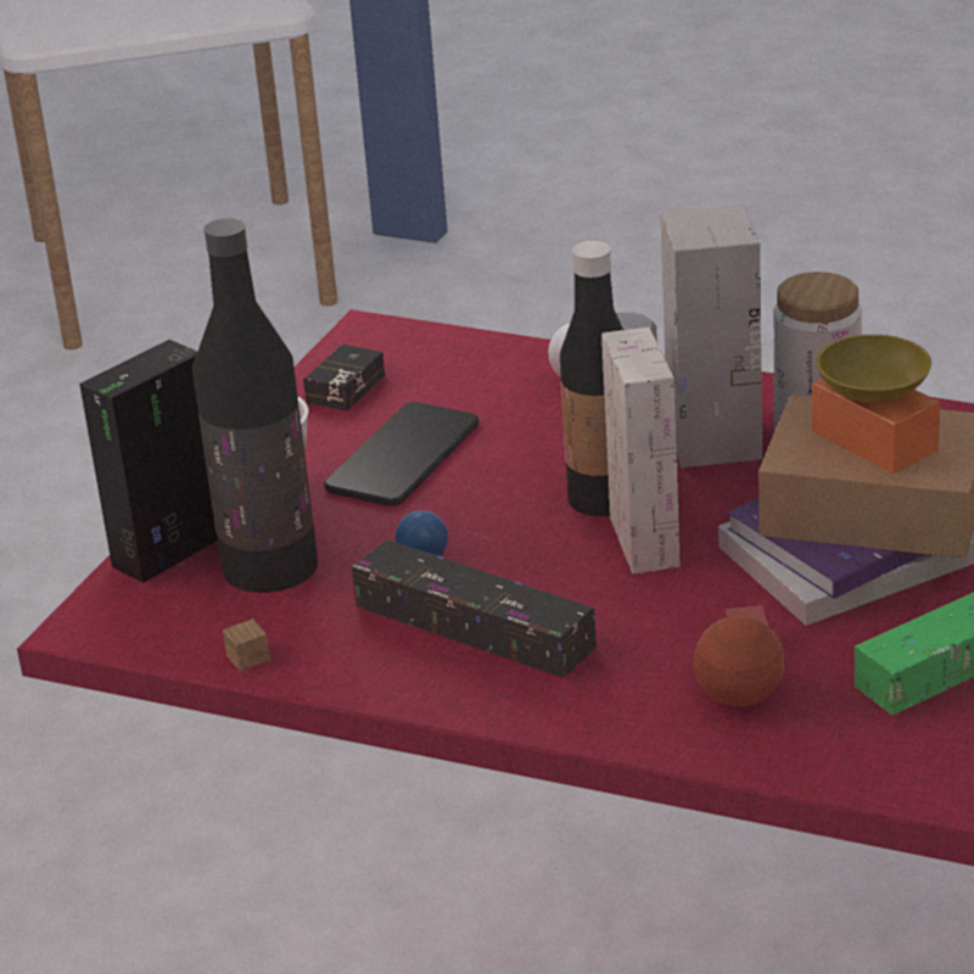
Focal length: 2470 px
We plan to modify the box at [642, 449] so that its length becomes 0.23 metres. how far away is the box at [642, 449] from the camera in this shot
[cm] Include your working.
True span ≈ 19.3 cm
Opposite edges: (636, 329), (648, 571)
Span in the image = √((648 − 636)² + (571 − 329)²) = 242 px
Distance from the camera = focal length × true span ÷ span in the image = 2470 × 19.3 ÷ 242 = 197.0 cm
